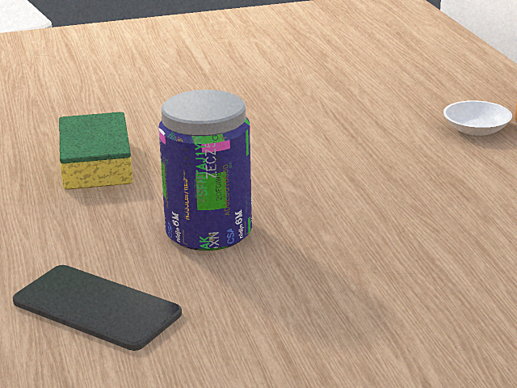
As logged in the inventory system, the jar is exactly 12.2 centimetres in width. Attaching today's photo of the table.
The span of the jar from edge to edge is 12.2 centimetres.
